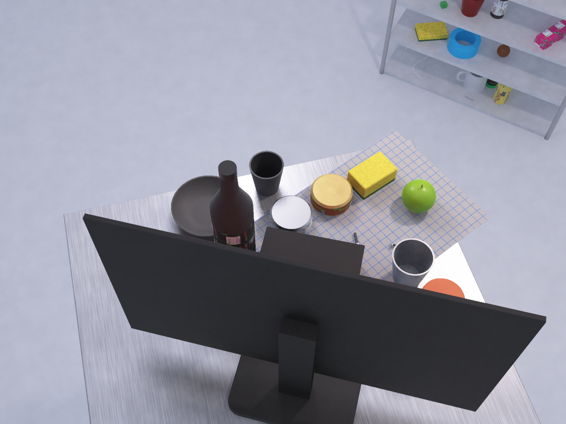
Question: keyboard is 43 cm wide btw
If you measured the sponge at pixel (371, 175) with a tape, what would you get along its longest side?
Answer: 9.5 cm

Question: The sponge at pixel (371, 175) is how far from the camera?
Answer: 146.8 cm

